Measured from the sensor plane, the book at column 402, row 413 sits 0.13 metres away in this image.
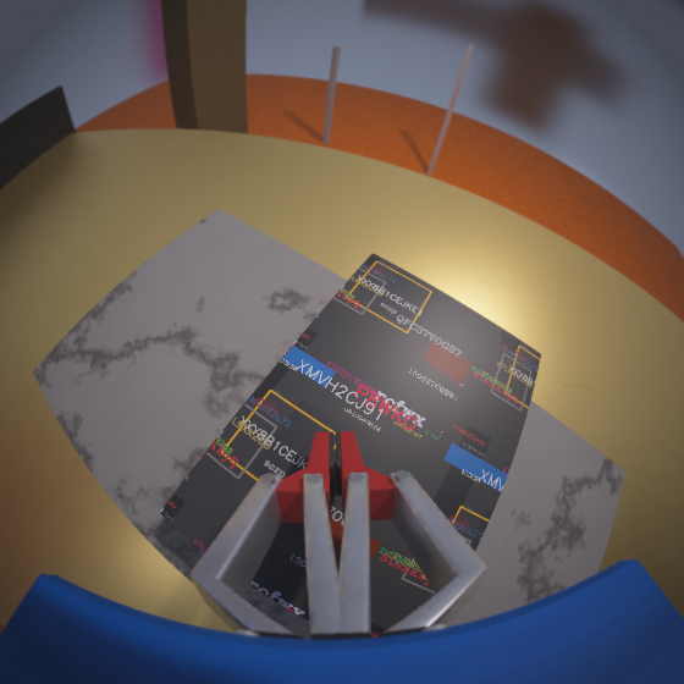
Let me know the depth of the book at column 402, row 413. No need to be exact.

0.13 metres.

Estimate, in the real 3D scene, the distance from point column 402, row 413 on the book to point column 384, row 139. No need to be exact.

2.32 metres.

